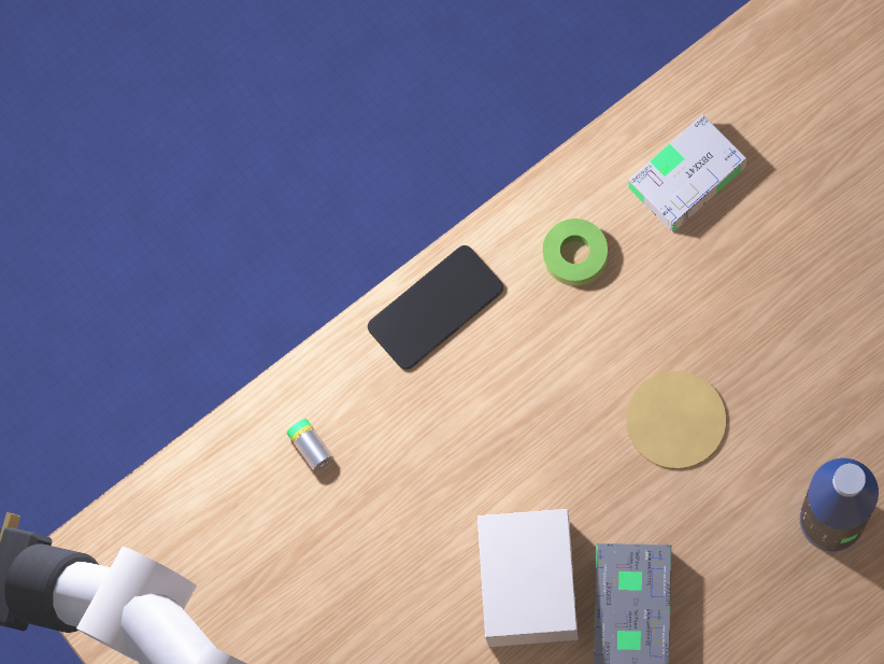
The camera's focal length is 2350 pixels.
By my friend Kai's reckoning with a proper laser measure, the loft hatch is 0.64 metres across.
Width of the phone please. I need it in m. 0.07
